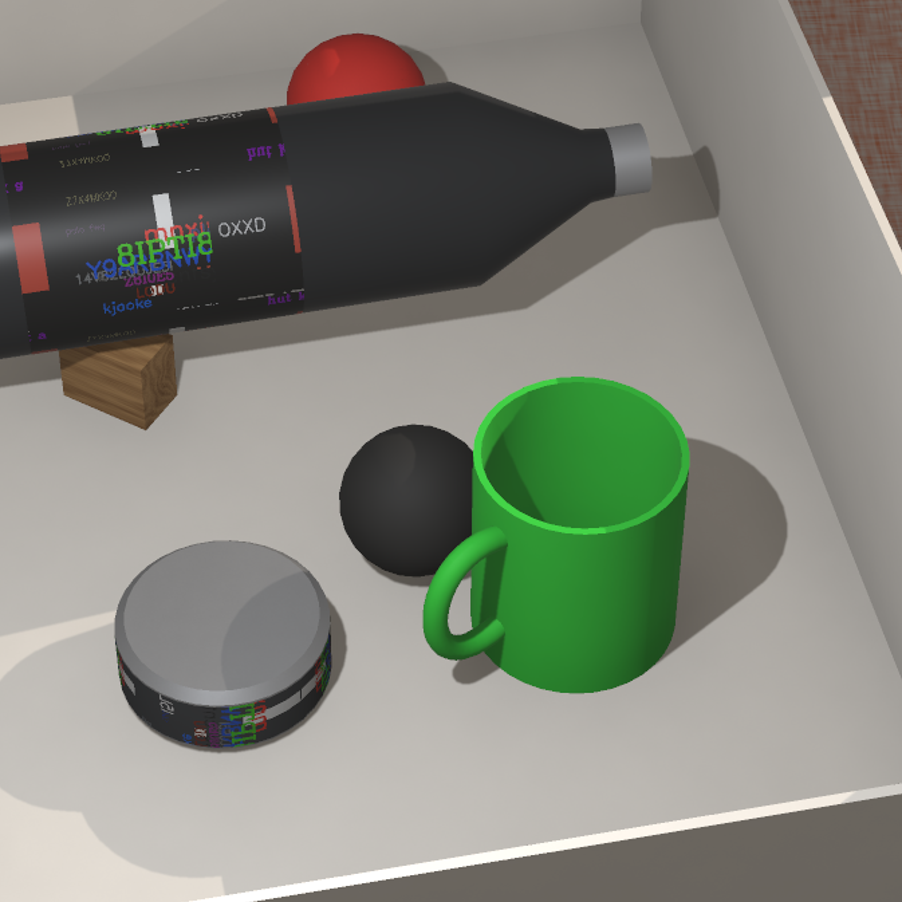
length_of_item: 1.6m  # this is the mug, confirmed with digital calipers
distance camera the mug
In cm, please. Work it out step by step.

1.6m can't be right, so I'll go by the picture.
Physical size: about 12.5 cm
Edges: (528, 683), (621, 383)
Size in the image = sqrt((621 - 528)^2 + (683 - 383)^2) = 314 px
Focal length: about 3130 px
Distance = focal length * physical size / size in the image = 3130 * 12.5 / 314 = 124.6 cm
